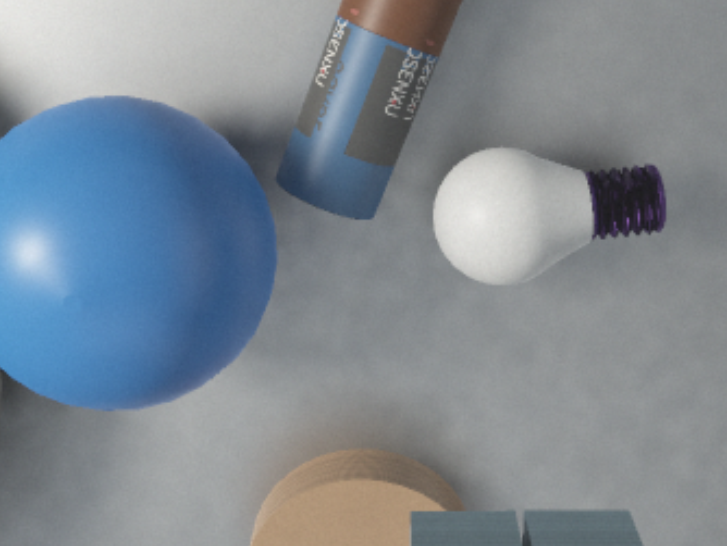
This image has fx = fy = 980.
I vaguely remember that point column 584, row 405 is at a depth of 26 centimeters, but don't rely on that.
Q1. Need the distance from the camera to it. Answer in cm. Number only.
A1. 21.7

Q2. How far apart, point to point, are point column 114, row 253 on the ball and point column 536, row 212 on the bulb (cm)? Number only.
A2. 7.6

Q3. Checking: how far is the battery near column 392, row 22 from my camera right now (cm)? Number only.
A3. 17.3

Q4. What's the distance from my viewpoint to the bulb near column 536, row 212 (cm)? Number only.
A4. 17.8

